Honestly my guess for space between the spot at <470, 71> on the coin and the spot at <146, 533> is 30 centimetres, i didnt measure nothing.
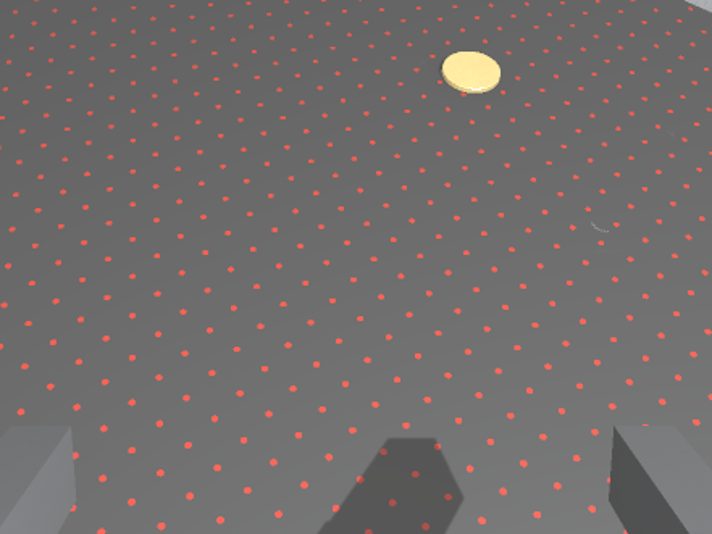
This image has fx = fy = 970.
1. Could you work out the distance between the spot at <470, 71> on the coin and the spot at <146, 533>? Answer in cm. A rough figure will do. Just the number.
19
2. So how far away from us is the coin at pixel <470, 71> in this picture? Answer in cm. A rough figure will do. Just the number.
32
